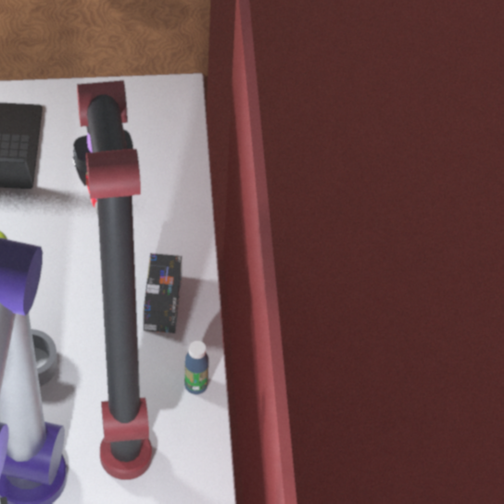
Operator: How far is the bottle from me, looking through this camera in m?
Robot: About 3.77 m
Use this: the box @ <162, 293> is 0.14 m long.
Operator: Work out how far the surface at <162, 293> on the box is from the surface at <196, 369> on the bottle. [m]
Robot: About 0.18 m
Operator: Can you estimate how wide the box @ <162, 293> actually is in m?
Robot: About 0.06 m
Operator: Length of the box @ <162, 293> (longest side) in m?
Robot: 0.14 m
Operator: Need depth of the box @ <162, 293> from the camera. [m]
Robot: About 3.74 m
